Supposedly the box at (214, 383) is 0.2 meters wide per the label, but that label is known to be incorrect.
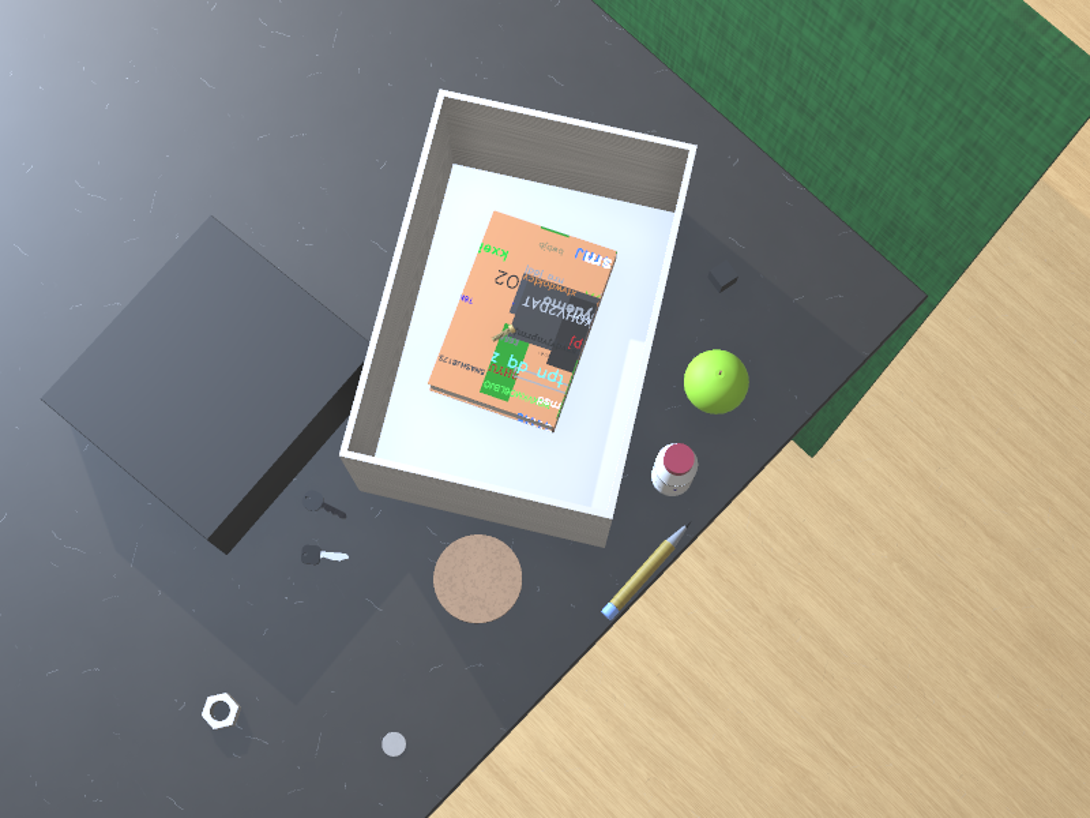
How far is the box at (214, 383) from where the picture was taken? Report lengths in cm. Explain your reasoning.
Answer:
Physical size ≈ 23.8 cm
Endpoints: (128, 305), (310, 459)
Apparent size = sqrt((310 - 128)^2 + (459 - 305)^2) = 238 px
Focal length ≈ 1540 px
Depth = focal length * physical size / apparent size = 1540 * 23.8 / 238 = 154.0 cm
